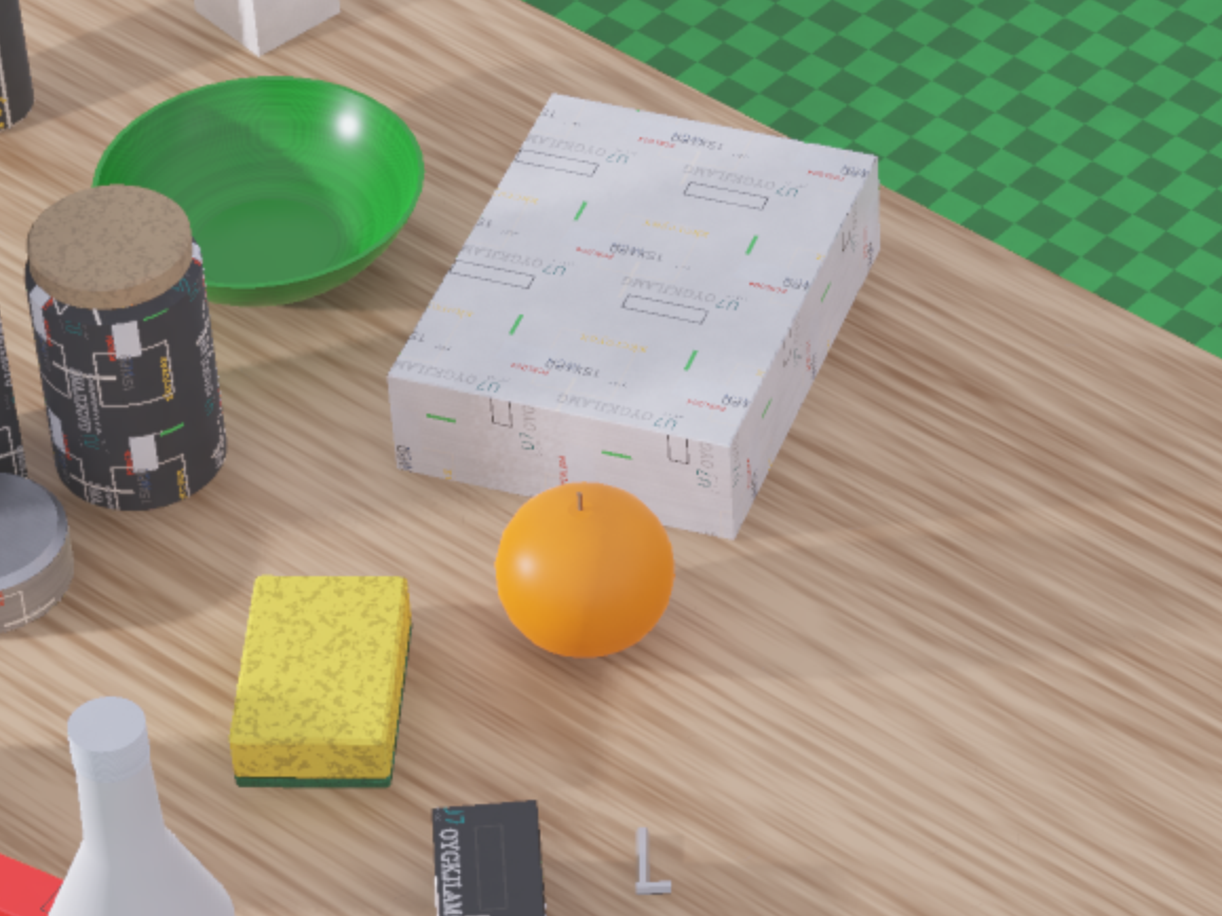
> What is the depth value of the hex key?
2.43 m
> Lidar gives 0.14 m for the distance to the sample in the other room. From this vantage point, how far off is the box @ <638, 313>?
2.62 m
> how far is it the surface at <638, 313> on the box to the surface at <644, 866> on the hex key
0.32 m
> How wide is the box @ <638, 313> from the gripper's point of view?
0.19 m
